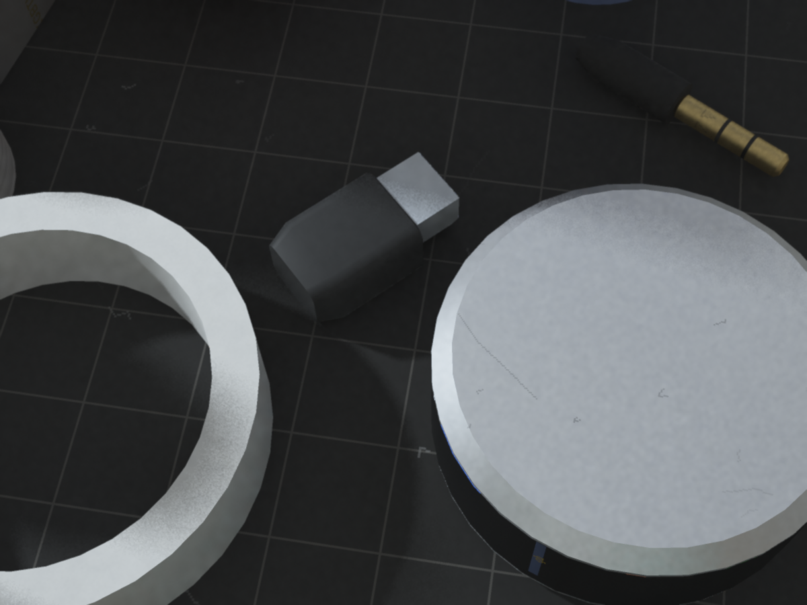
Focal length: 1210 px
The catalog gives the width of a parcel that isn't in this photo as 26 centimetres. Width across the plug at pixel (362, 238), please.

2.5 centimetres

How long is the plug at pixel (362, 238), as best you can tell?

4.3 centimetres

